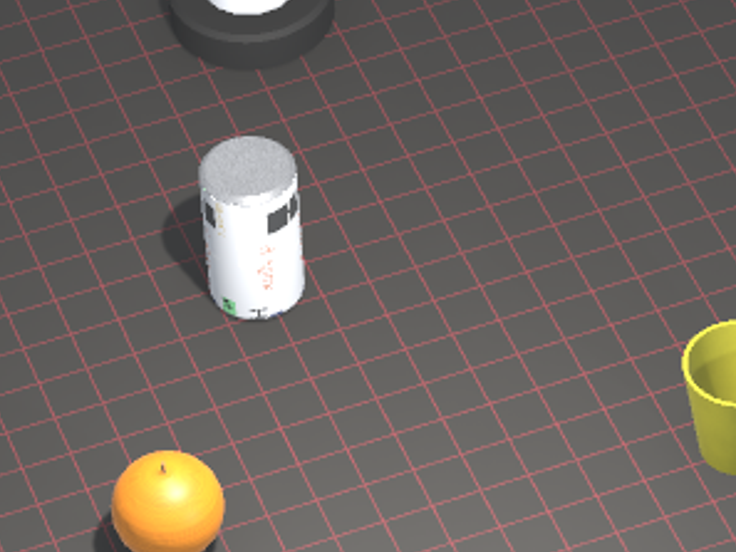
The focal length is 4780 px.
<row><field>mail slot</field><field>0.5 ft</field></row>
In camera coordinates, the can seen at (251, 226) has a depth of 10.6 ft.
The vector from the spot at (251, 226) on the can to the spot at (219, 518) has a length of 0.7 ft.
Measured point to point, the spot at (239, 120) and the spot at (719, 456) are 1.6 ft apart.
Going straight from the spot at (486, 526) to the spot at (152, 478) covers 0.7 ft.
